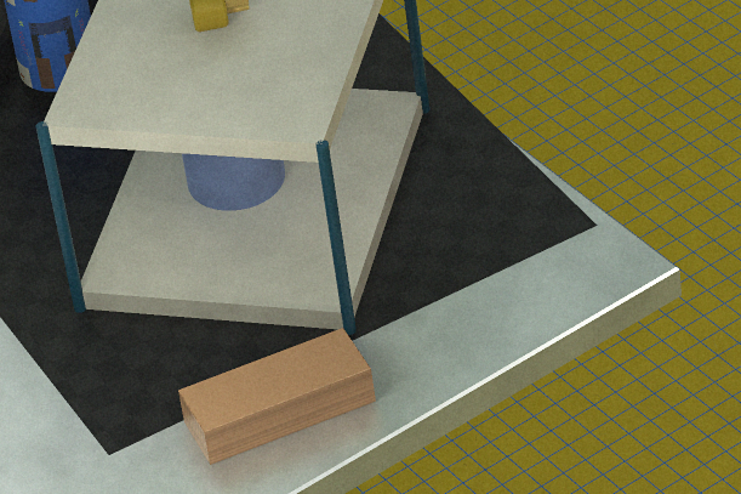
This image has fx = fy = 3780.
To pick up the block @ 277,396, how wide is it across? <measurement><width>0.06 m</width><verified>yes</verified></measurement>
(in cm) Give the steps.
Real size = 6.0 cm (given)
Answer: 6.0 cm
